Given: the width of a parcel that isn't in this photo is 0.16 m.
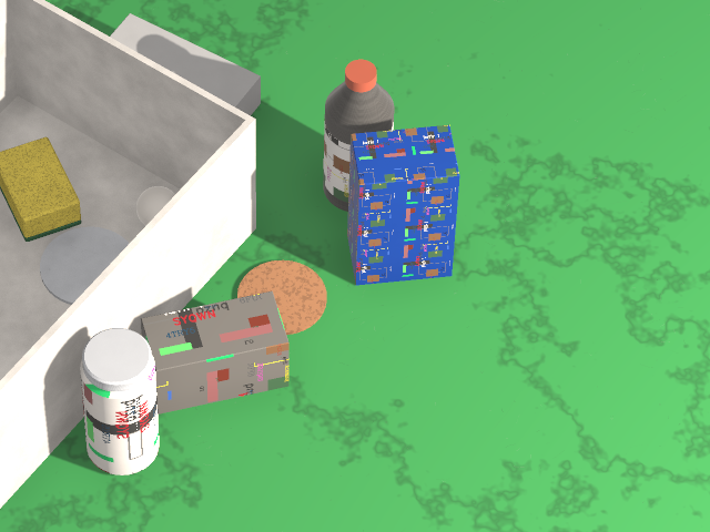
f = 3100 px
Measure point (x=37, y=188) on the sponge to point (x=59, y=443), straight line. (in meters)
0.28 m
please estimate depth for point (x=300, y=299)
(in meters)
2.99 m
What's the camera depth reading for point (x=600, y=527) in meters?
2.85 m
